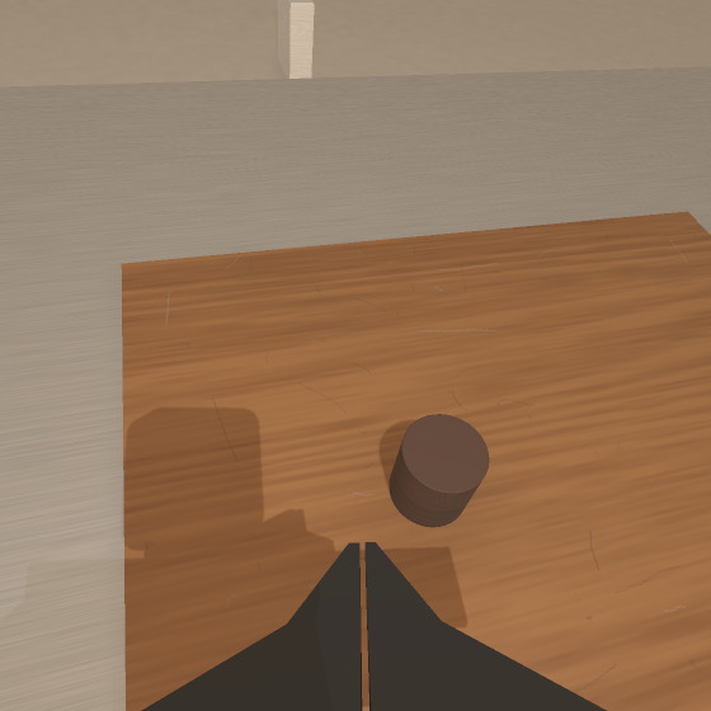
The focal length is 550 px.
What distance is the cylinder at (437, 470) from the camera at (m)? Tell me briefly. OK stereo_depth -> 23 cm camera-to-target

According to the information above, 0.23 metres.

